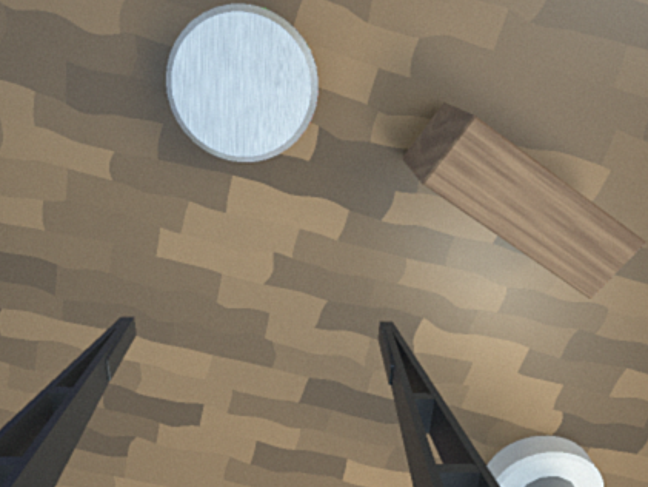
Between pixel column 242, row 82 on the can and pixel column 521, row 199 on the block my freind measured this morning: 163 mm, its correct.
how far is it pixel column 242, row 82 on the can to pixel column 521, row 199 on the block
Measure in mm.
163
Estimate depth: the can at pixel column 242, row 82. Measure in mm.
267
